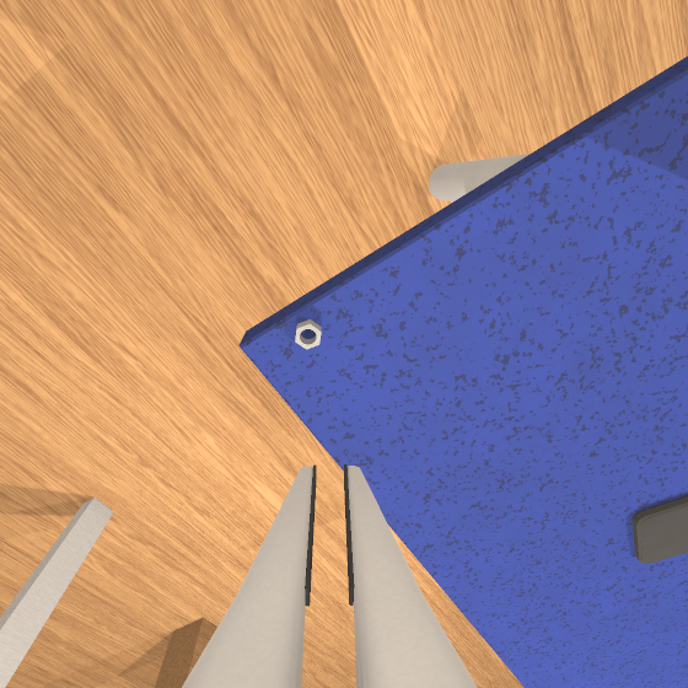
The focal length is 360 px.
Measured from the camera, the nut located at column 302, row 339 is 23.5 cm away.
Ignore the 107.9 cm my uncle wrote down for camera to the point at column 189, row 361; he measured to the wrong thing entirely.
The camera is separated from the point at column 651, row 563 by 35.8 cm.
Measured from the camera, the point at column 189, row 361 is 116.4 cm away.
